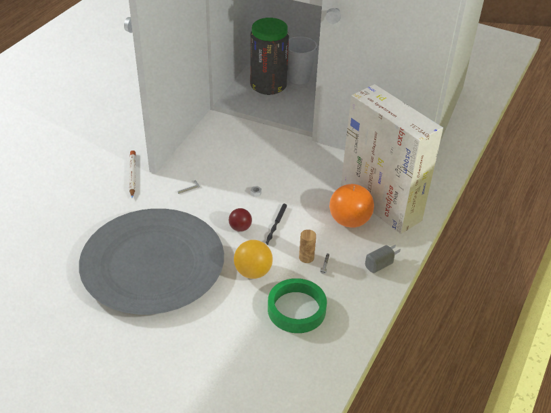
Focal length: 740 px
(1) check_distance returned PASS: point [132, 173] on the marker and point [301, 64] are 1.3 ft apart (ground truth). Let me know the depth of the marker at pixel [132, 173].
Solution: 4.1 ft
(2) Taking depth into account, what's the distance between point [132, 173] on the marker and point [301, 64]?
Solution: 1.3 ft
